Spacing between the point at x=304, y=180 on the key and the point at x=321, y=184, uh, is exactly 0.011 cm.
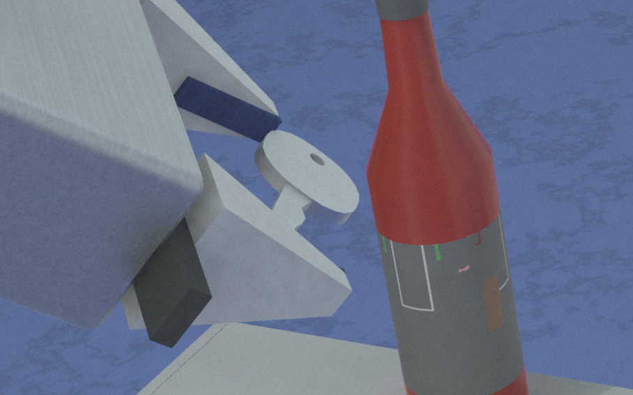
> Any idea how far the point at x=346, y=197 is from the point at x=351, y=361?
97.3 cm
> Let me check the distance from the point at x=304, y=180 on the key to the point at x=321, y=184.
It looks closer to 0.5 cm, so I'd double-check that 0.011 cm.
